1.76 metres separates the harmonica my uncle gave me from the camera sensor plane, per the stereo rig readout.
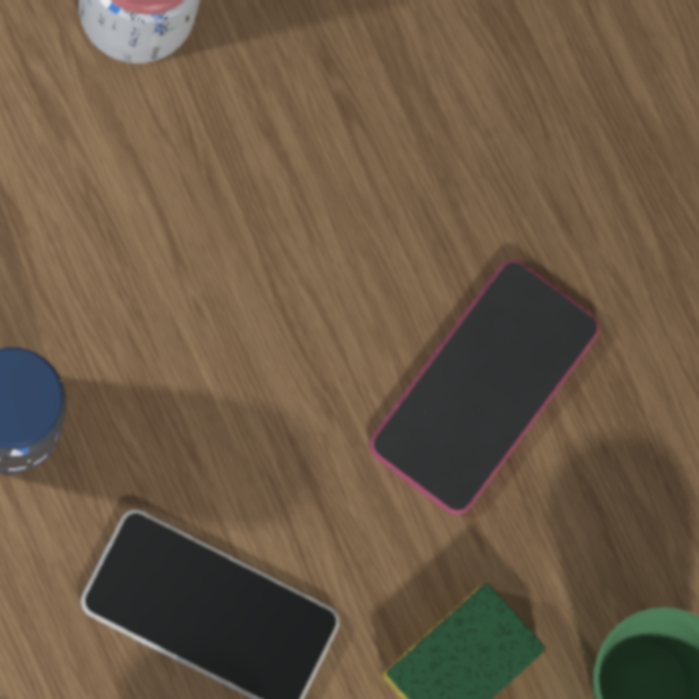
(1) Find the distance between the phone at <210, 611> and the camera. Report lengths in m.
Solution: 2.1 metres
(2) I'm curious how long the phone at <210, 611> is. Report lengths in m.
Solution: 0.15 metres
